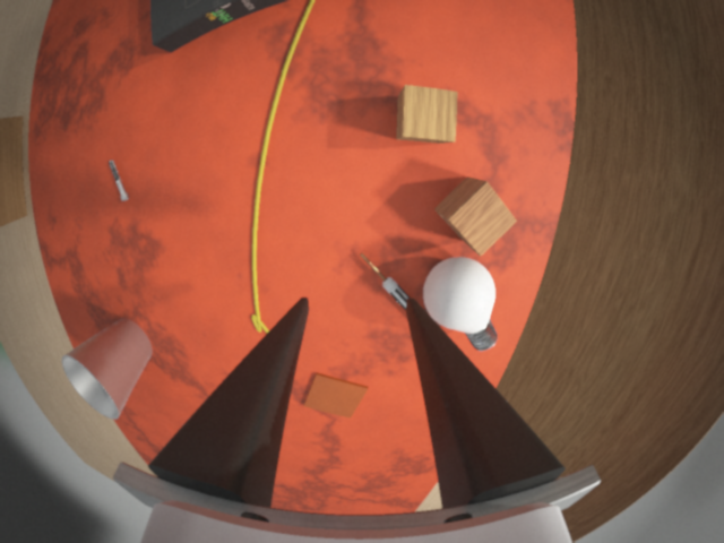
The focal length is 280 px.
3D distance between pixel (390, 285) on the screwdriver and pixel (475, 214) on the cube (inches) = 3.5
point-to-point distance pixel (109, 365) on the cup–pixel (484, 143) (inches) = 16
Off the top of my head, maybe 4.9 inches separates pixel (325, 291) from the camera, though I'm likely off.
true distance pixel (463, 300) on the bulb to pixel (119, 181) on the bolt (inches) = 12.7
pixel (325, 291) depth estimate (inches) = 9.6
